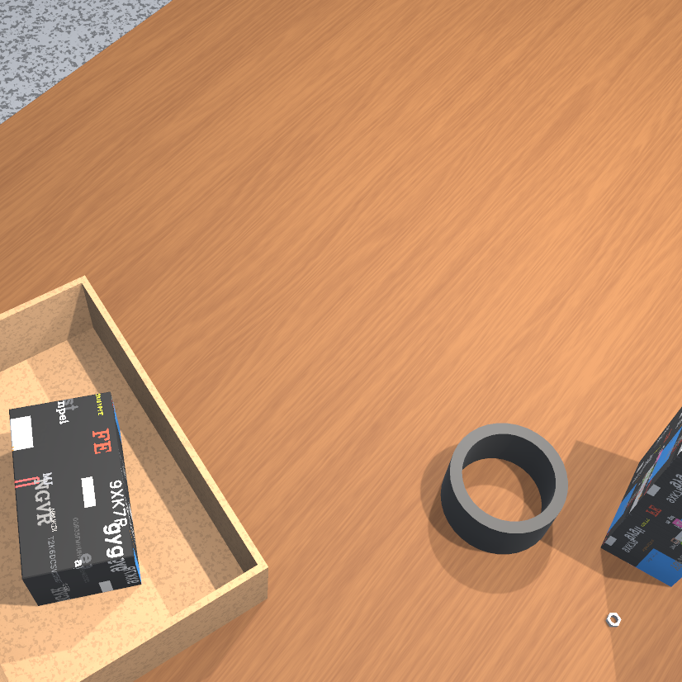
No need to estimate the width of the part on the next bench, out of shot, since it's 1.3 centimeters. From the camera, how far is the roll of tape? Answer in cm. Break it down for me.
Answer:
Real span ≈ 9.2 cm
Edge pixels: (450, 462), (556, 515)
Span in pixels = √((556 − 450)² + (515 − 462)²) = 119 px
Focal length ≈ 1010 px
Distance from the camera = focal length × real span ÷ span in pixels = 1010 × 9.2 ÷ 119 = 78.1 cm
